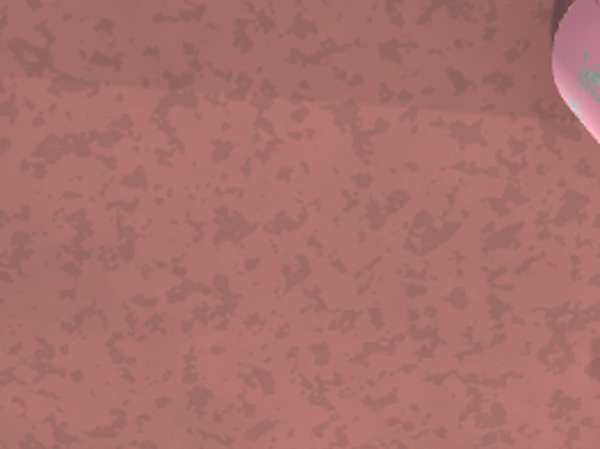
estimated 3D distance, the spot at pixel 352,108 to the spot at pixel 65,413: 156 millimeters
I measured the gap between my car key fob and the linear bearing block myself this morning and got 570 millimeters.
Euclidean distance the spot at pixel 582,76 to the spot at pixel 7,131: 175 millimeters
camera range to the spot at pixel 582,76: 271 millimeters
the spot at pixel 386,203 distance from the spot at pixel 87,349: 117 millimeters
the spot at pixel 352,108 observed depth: 307 millimeters
